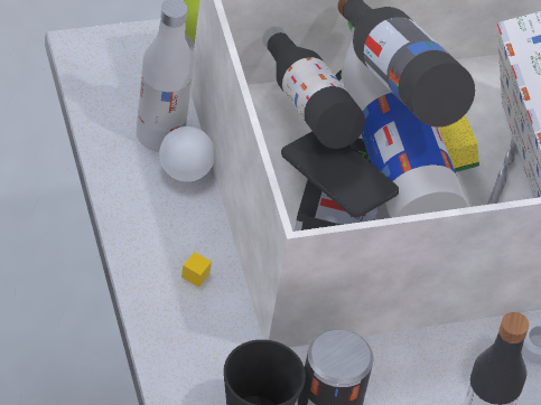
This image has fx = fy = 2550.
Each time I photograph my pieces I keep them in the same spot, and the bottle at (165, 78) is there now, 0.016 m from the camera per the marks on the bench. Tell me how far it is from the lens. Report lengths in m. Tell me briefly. 0.016 m can't be right. It looks like about 3 m.
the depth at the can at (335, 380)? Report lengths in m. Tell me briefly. Its depth is about 2.8 m.
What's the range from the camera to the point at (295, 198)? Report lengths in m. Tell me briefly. Roughly 3.1 m.
